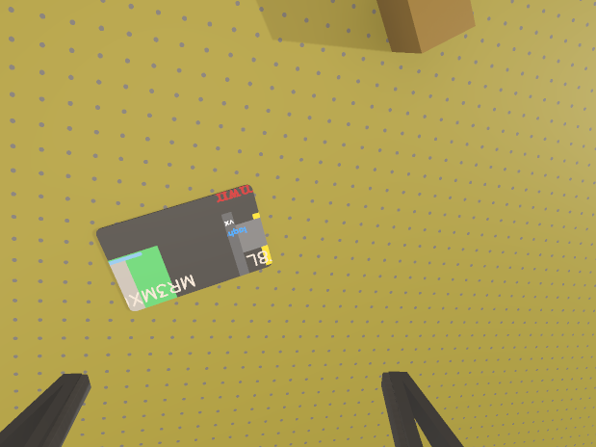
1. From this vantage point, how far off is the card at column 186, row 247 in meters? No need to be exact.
0.25
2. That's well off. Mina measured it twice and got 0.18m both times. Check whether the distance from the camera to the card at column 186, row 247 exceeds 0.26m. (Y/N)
N
